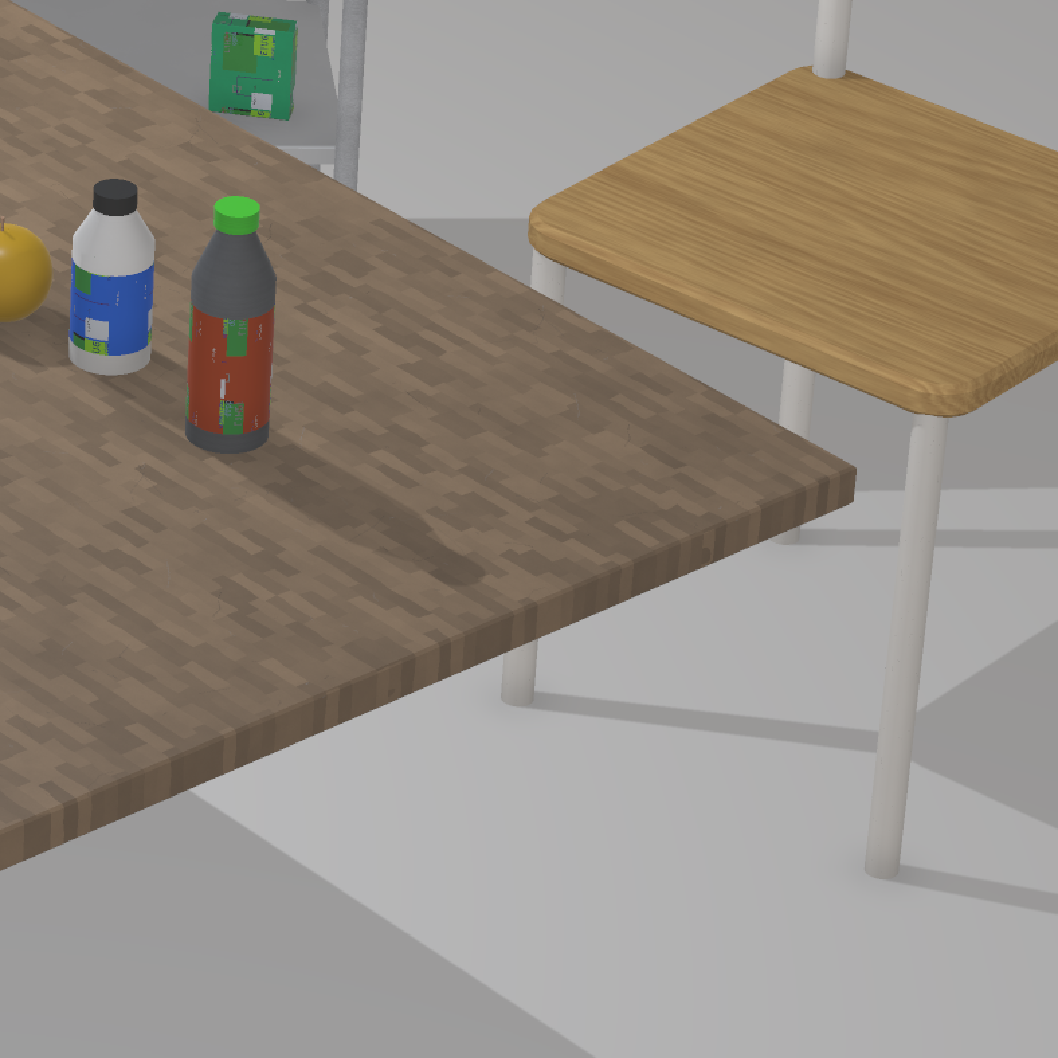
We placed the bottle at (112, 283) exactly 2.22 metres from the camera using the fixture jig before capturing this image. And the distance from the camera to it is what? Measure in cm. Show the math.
Depth = 222.0 cm (your figure)
Answer: 222.0 cm
